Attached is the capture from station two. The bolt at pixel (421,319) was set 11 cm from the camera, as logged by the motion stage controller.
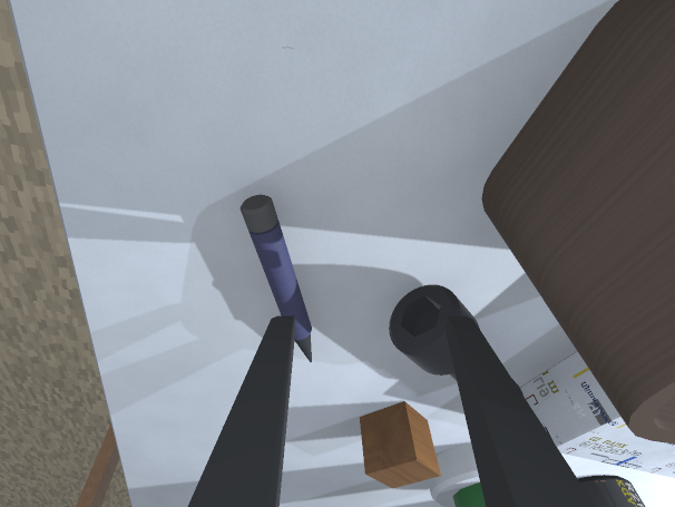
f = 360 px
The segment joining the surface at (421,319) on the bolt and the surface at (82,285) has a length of 10 cm.
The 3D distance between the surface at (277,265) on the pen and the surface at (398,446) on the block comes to 10.1 cm.
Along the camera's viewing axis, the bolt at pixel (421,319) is 11 cm out.
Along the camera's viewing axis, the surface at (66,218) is 8.7 cm out.
